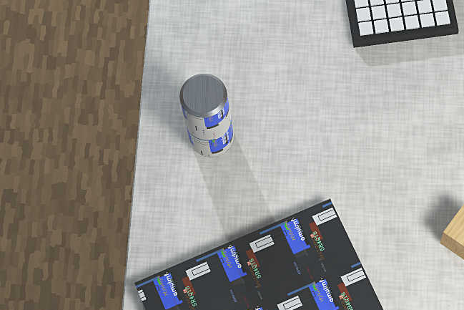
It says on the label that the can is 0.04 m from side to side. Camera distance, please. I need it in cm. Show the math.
Real span: about 4.0 cm (given)
Opposite edges: (184, 120), (229, 110)
Span in the image = sqrt((229 - 184)^2 + (120 - 110)^2) = 46 px
Focal length: about 1360 px
Distance = focal length * real span / span in the image = 1360 * 4.0 / 46 = 118.3 cm
